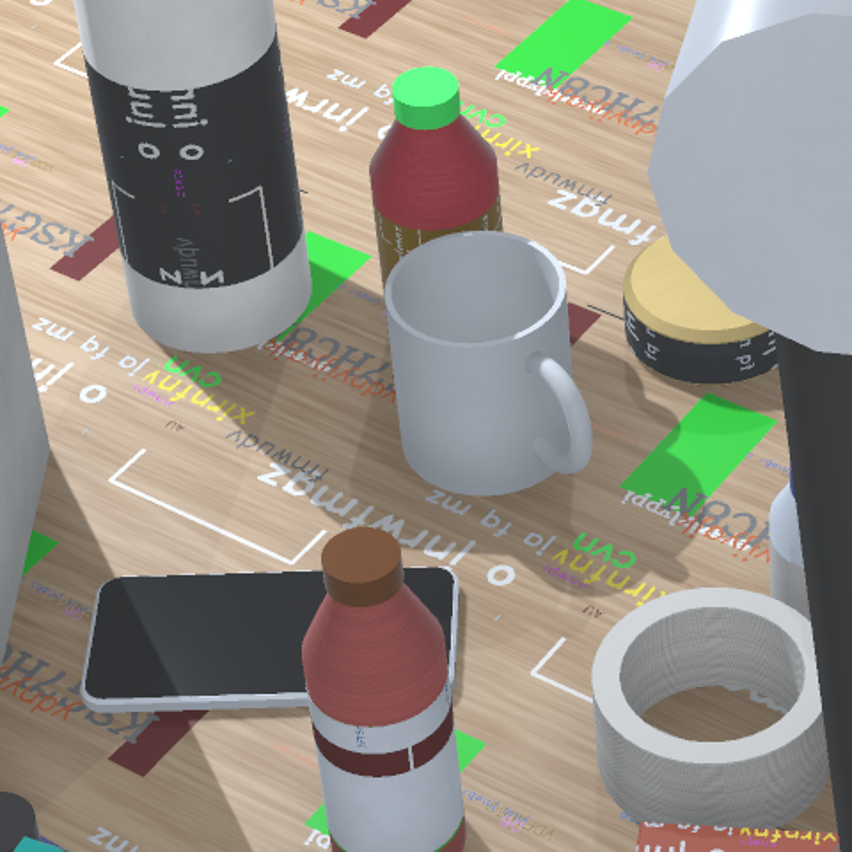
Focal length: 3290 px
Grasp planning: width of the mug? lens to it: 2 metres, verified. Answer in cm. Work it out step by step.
Depth = 200.0 cm (as stated)
Edges: (394, 378), (569, 348)
Apparent size = sqrt((569 - 394)^2 + (378 - 348)^2) = 178 px
Physical size = depth * apparent size / focal length = 200.0 * 178 / 3290 = 10.8 cm
